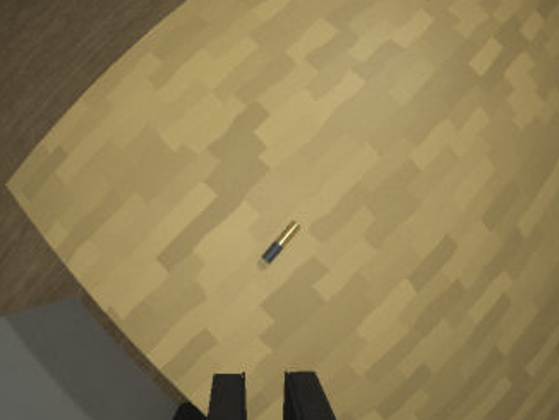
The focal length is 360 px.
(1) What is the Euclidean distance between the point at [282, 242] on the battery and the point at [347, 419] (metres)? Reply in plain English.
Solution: About 0.194 m.
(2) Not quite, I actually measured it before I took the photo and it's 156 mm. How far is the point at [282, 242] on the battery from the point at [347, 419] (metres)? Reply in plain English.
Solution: It's 0.156 m, as stated.
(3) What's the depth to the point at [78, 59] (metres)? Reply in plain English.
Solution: That's 0.77 m.
